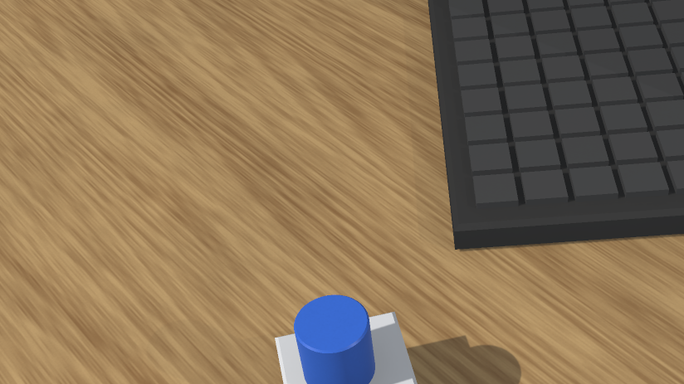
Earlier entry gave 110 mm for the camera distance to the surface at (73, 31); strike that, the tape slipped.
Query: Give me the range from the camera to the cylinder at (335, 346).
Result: 295 mm from the camera.
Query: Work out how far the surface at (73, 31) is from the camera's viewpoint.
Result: Roughly 540 mm.
